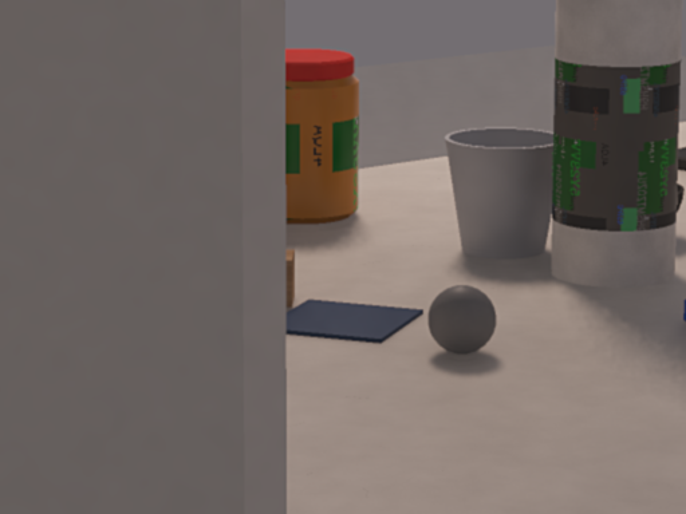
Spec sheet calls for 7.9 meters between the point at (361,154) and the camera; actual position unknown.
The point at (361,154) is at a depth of 5.95 meters.
